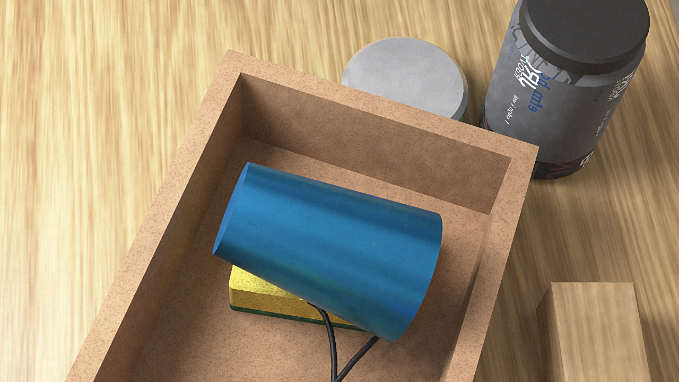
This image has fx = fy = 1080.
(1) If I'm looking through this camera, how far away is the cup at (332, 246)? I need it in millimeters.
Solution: Approximately 557 millimetres.
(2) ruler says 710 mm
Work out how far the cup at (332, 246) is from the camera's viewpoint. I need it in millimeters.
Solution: 710 millimetres.
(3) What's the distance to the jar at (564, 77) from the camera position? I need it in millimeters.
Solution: Approximately 796 millimetres.
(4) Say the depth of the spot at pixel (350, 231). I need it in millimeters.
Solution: Approximately 713 millimetres.
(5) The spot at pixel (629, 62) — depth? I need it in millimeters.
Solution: Approximately 797 millimetres.
